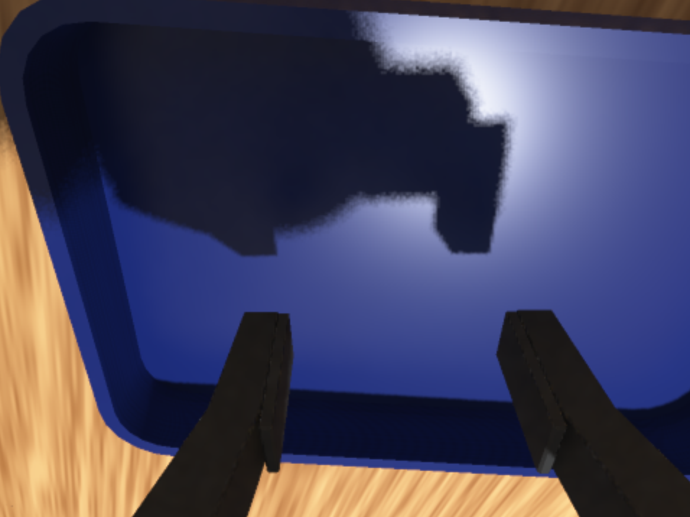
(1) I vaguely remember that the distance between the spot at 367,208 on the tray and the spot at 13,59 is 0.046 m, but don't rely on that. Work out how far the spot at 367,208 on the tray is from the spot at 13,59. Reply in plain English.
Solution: A string stretched from the spot at 367,208 on the tray to the spot at 13,59 would measure 0.081 m.
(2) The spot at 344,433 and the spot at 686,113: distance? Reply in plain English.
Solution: As the crow flies, the spot at 344,433 to the spot at 686,113 is 0.129 m.
